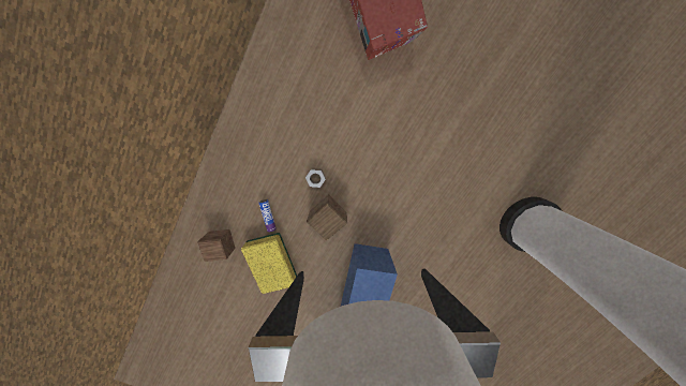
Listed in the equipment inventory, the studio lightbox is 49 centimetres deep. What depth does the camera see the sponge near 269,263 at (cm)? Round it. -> Around 38 centimetres.
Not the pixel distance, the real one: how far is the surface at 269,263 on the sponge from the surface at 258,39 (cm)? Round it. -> Around 32 centimetres.
